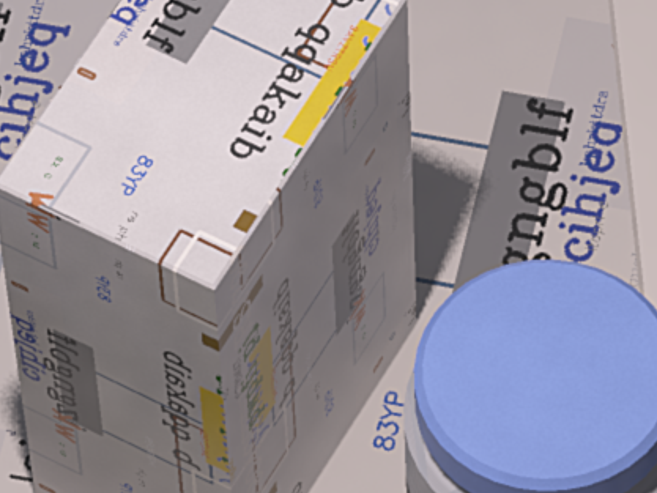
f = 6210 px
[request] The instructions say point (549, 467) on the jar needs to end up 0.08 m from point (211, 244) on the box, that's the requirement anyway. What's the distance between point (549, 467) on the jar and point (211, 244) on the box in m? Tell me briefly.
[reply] Roughly 0.1 m.
